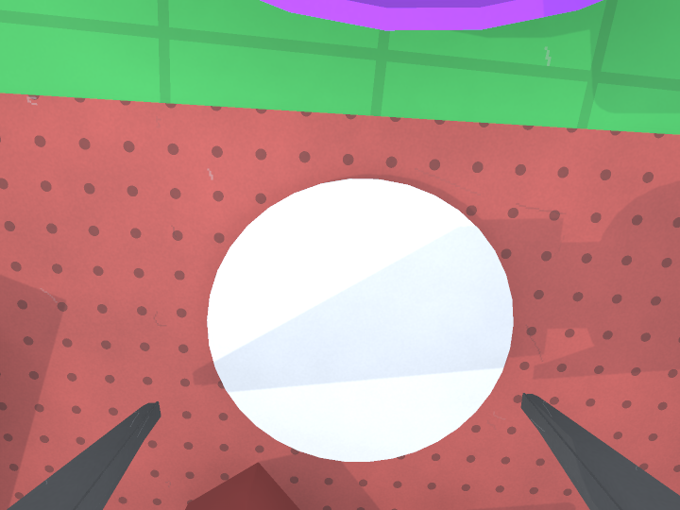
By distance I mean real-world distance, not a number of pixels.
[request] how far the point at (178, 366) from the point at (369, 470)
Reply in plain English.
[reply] The straight-line distance between the point at (178, 366) and the point at (369, 470) is 7 centimeters.
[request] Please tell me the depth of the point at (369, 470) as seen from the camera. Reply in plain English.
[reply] Relative to the camera, the point at (369, 470) sits at a depth of 11.3 centimeters.
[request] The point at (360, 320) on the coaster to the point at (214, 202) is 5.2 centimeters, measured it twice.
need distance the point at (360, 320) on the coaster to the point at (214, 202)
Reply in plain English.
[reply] From the point at (360, 320) on the coaster to the point at (214, 202) it is 5.2 centimeters.
